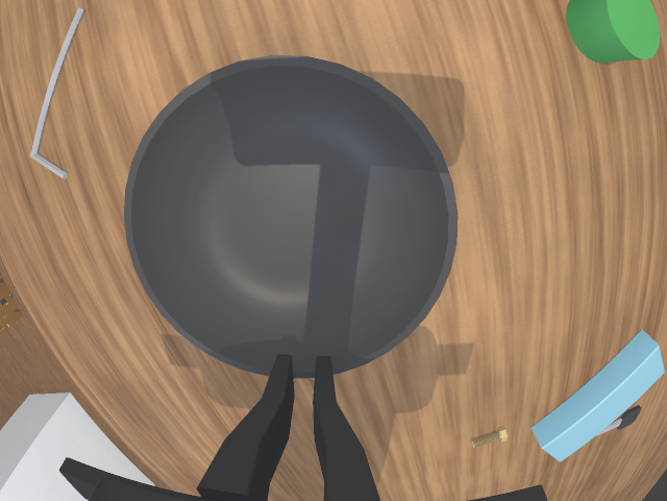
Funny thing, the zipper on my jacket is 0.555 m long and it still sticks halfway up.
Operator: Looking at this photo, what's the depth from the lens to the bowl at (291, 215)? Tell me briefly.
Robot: The scene depth at the bowl at (291, 215) is 0.12 m.
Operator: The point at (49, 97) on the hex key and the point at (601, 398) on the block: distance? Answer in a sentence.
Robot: Going straight from the point at (49, 97) on the hex key to the point at (601, 398) on the block covers 0.324 m.
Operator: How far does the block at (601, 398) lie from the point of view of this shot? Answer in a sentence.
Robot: The camera sees the block at (601, 398) at a depth of 0.143 m.
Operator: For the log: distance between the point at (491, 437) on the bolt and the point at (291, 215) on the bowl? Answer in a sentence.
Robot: A straight line from the point at (491, 437) on the bolt to the point at (291, 215) on the bowl would be 0.172 m long.
